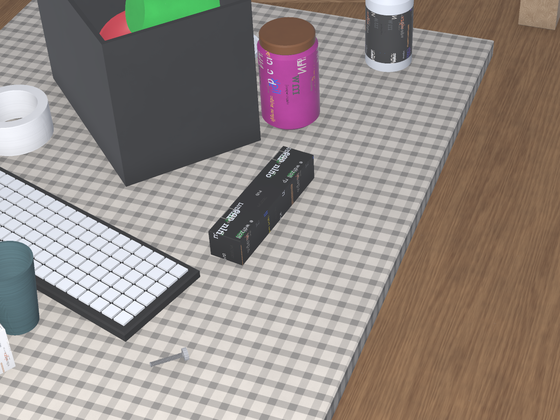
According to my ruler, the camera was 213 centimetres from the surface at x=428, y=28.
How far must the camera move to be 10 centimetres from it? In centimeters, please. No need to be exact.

203 centimetres.

